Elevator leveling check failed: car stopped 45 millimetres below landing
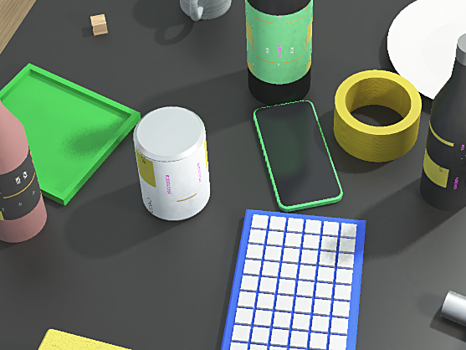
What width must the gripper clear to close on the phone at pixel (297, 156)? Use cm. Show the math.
Distance from the camera ≈ 120.9 cm
Opposite edges: (266, 164), (326, 146)
Size in pixels = √((326 − 266)² + (164 − 146)²) = 63 px
Focal length ≈ 1060 px
Actual size = distance from the camera × size in pixels / focal length = 120.9 × 63 / 1060 = 7.2 cm
